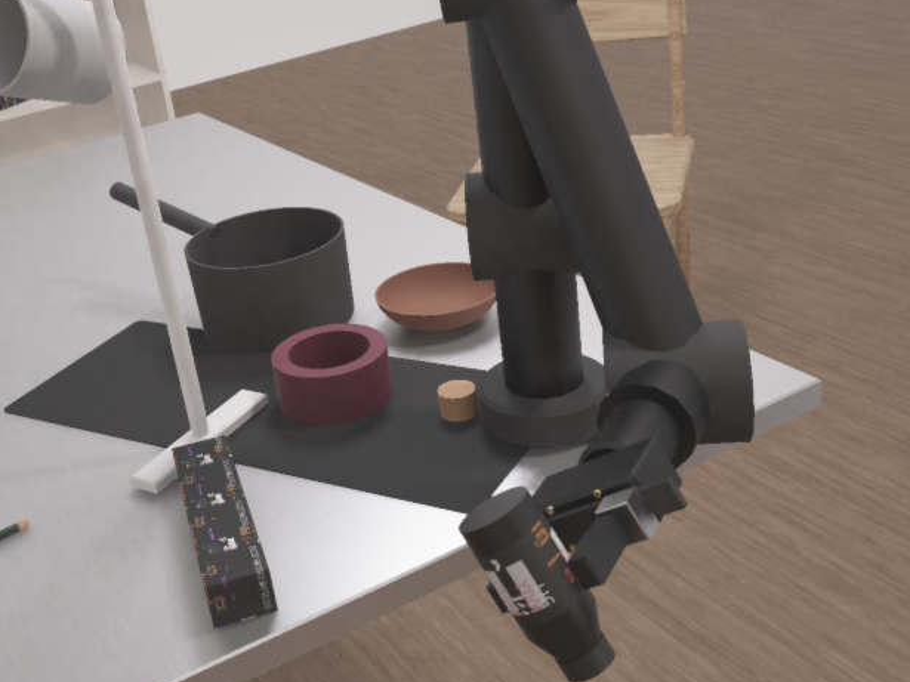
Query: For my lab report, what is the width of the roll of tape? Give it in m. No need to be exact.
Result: 0.1 metres
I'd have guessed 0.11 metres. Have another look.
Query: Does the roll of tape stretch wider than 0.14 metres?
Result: no
